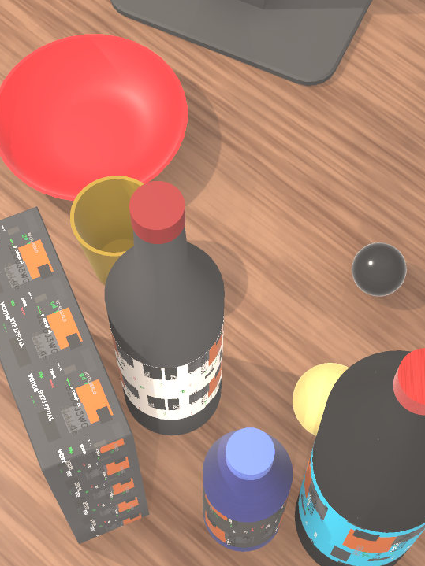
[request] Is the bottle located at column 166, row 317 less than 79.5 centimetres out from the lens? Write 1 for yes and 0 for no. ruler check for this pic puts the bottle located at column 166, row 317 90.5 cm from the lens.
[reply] 0.
